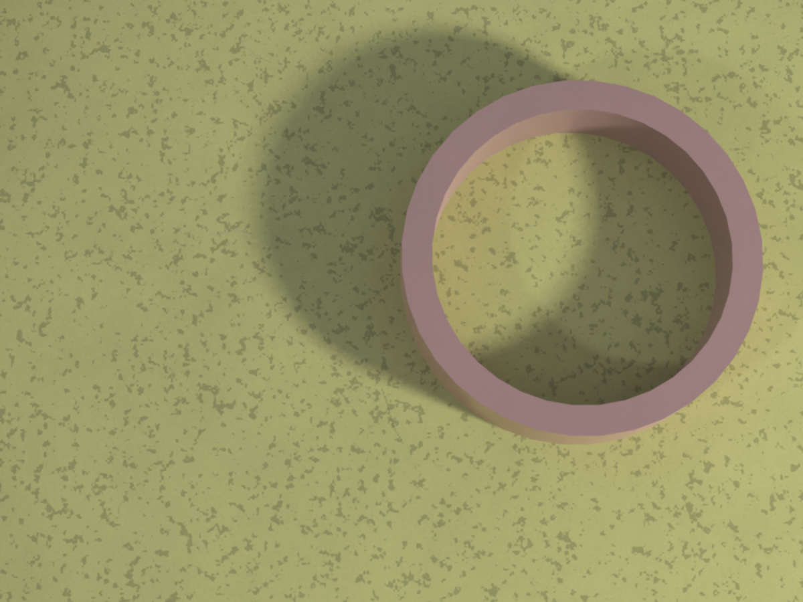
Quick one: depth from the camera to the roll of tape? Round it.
51 cm
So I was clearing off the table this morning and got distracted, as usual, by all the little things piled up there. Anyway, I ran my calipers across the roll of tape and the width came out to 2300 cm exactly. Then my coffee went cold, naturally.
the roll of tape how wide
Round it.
2300 cm can't be right. It looks like about 9 cm.
